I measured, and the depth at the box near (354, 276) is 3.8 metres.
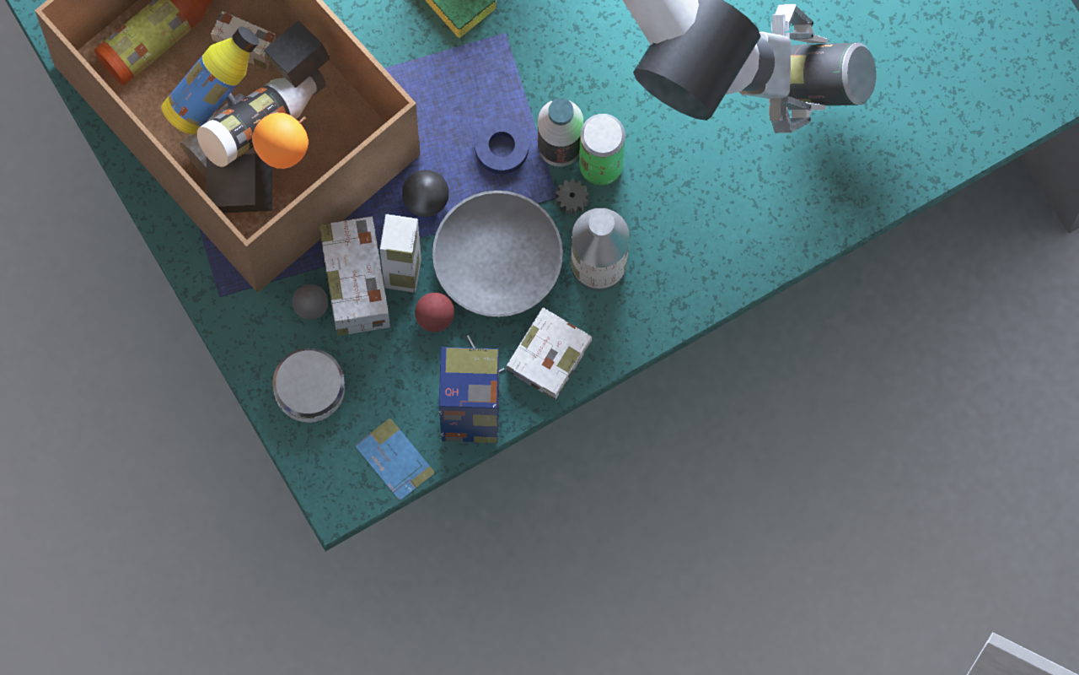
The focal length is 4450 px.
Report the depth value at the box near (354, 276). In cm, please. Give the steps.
Depth: about 380.0 cm (from the question)
So the depth is 380.0 cm.
